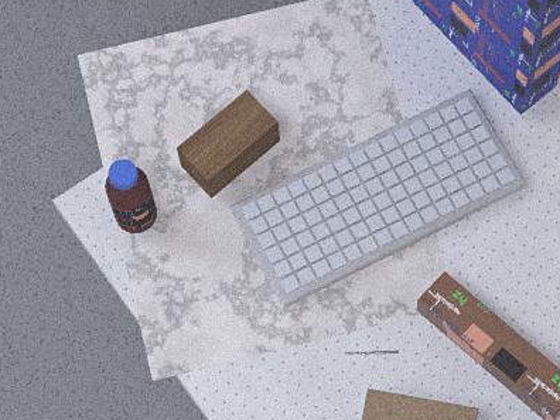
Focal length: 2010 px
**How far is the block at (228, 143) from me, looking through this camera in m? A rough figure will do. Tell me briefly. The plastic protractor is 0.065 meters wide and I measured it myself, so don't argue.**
2.2 meters from the camera.

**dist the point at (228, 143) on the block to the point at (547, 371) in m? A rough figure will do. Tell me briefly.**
0.4 meters or so.

